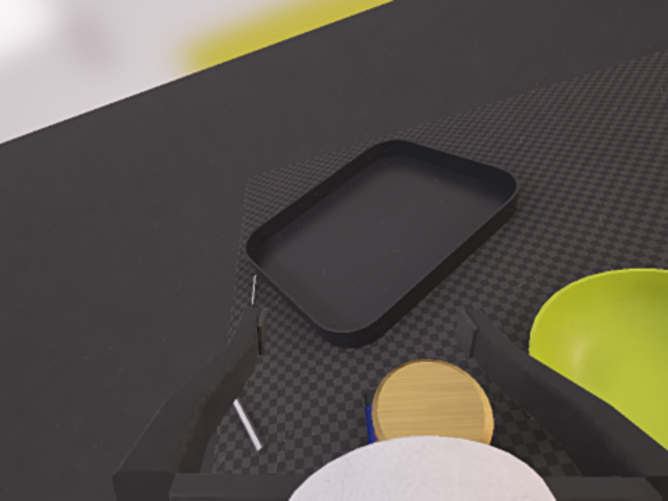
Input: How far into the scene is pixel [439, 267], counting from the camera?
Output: 40.9 centimeters.
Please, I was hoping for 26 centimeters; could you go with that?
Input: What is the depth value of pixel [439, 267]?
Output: 40.9 centimeters.
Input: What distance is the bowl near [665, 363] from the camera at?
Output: 31.4 centimeters.
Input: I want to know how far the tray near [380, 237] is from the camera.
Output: 49.7 centimeters.
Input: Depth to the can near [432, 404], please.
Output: 21.9 centimeters.
